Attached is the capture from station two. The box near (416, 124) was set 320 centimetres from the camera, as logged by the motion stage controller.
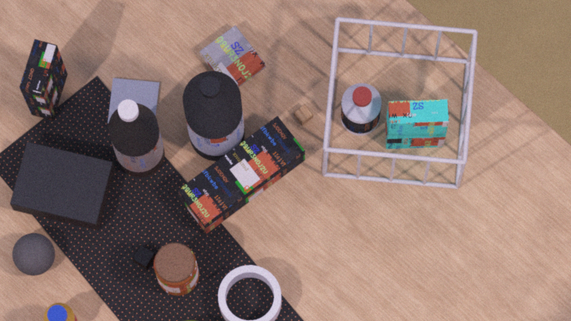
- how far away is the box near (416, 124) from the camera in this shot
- 320 centimetres
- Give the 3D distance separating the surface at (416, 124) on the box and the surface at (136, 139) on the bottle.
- 36 centimetres
